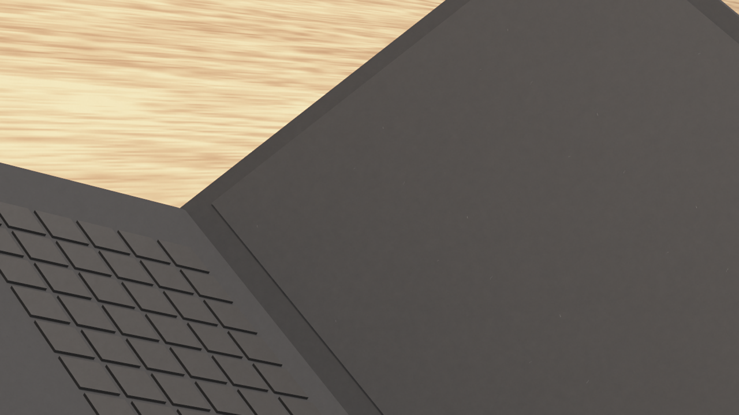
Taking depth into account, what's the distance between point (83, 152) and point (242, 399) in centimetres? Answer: About 19 cm.
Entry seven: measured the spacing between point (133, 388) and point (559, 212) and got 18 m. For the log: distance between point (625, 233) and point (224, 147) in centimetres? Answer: Close to 26.8 cm.
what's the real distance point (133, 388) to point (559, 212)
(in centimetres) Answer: It looks closer to 18 cm, so I'd double-check that 18 m.
